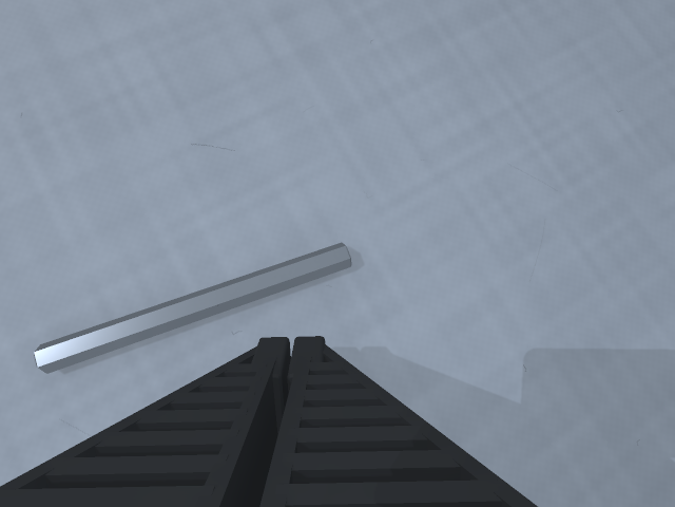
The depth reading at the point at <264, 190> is 5 inches.
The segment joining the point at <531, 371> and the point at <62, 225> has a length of 5.6 inches.
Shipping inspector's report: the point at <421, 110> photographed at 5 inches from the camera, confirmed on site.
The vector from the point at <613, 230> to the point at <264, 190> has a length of 4.1 inches.
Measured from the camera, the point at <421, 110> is 5 inches away.
